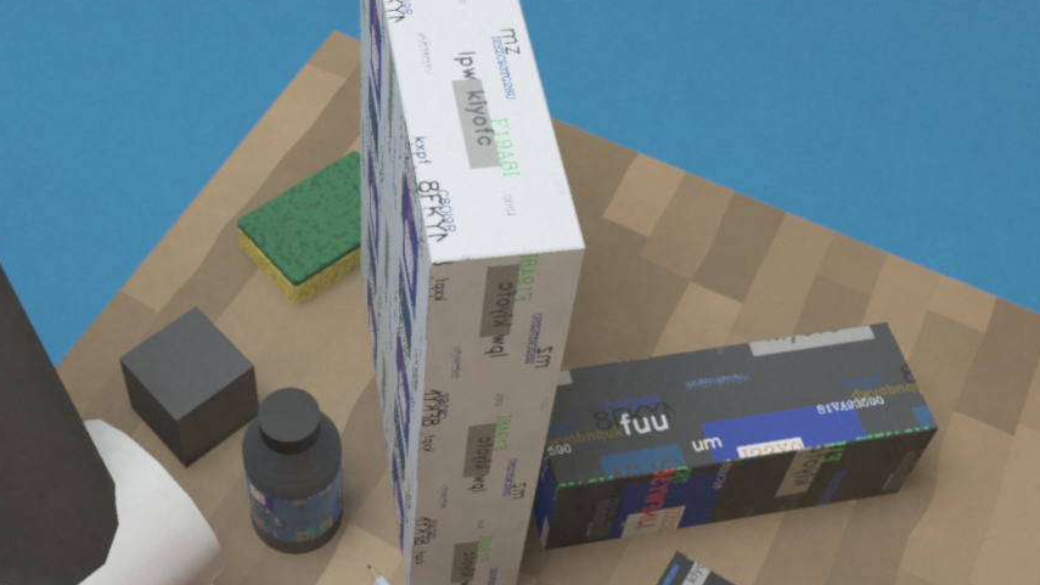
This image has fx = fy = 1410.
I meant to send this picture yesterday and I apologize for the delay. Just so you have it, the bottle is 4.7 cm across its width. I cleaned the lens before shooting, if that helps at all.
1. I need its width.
4.7 cm.
